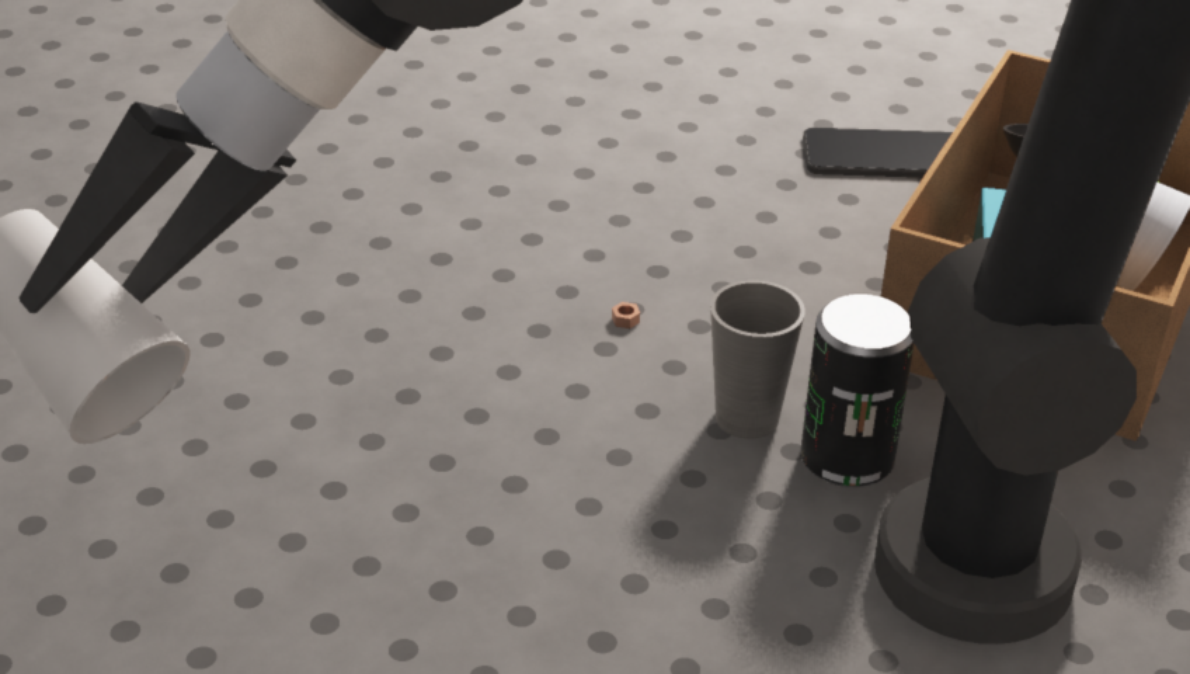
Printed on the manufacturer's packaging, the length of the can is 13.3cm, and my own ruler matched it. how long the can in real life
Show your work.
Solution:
Actual size ≈ 13.3 cm (given)
Answer: 13.3 cm
